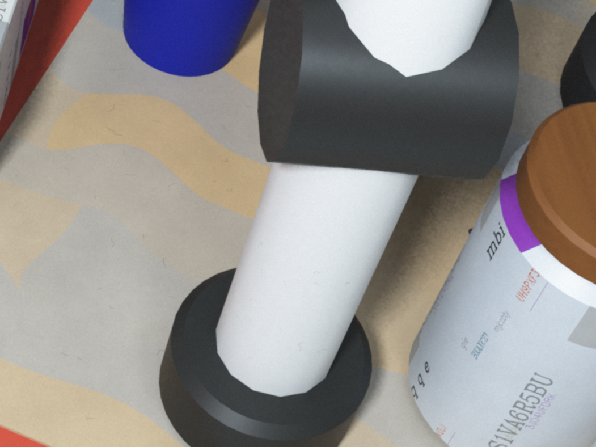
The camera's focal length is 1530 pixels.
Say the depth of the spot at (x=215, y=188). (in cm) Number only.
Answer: 63.8
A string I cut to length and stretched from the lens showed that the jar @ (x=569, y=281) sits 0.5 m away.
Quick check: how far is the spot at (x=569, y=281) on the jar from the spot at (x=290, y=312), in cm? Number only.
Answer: 9.2
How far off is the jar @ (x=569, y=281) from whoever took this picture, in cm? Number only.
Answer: 50
